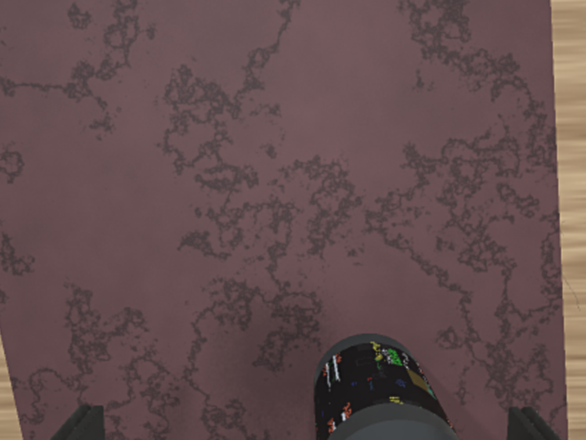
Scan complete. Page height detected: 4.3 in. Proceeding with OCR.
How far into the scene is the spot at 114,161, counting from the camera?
11.3 in
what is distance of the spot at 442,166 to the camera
11.2 in
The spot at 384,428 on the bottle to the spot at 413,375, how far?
2.2 in
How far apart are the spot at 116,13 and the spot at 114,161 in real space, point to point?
3 in
